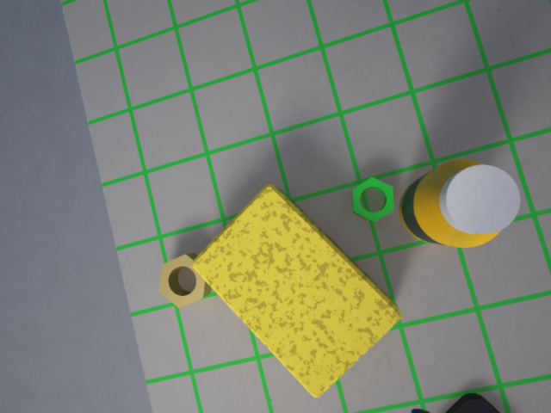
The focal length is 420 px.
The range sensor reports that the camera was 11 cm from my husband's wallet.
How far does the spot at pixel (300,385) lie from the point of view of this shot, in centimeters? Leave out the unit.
28.5
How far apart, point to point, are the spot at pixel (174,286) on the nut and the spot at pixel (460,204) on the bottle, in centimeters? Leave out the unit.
19.7
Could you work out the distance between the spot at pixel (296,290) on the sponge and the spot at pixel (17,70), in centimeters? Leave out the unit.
133.4
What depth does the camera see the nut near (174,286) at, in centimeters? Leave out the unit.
29.3
